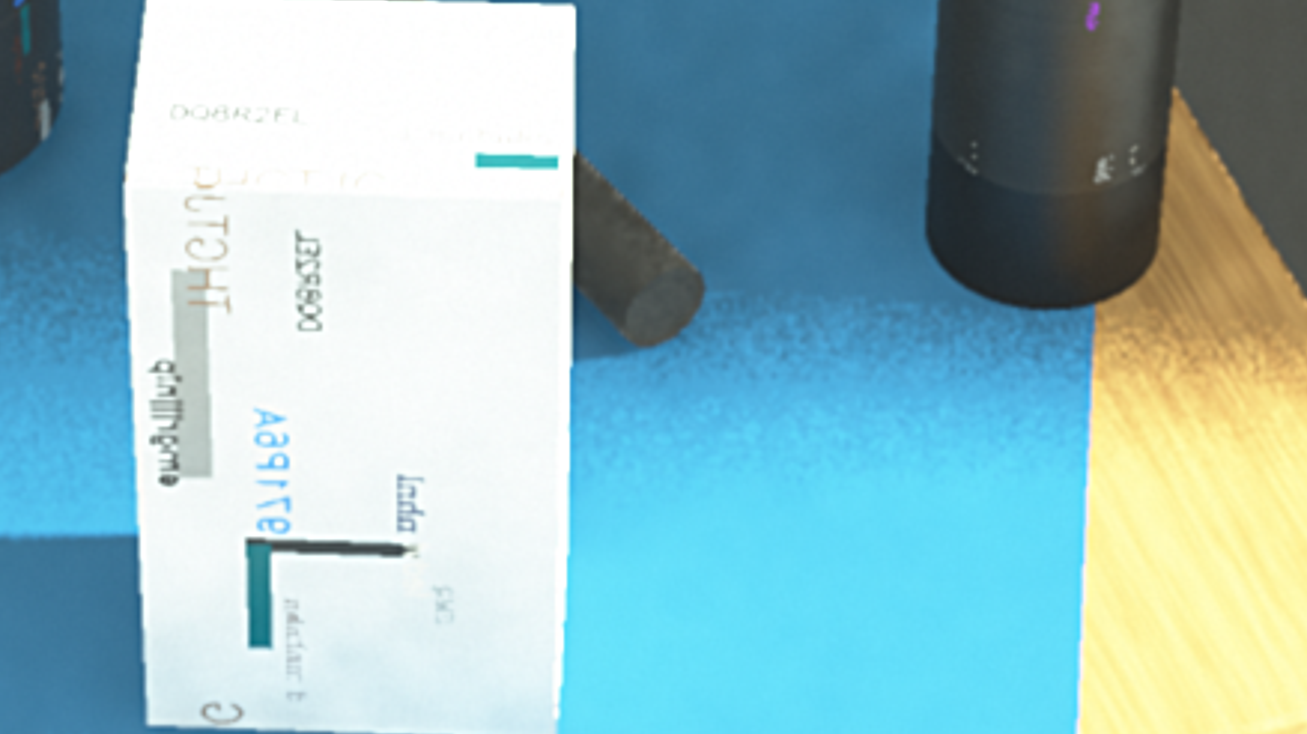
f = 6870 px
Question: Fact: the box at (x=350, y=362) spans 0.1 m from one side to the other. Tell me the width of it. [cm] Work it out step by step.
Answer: True size = 10.0 cm (your figure)
No estimate is needed, so the answer is 10.0 cm.
